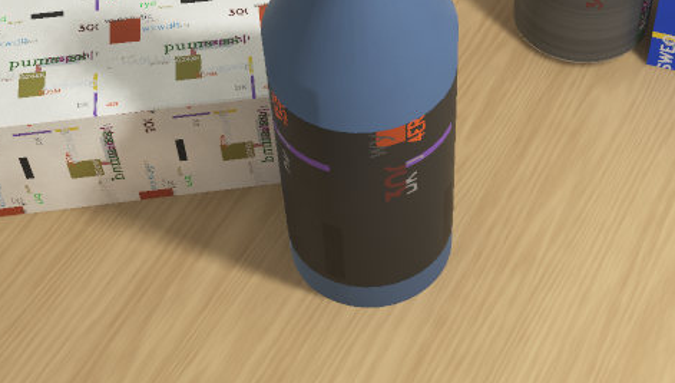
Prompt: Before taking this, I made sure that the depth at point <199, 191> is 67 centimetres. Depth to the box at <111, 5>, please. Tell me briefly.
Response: Depth: 66.3 centimetres.

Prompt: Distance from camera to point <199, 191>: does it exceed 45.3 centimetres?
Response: yep

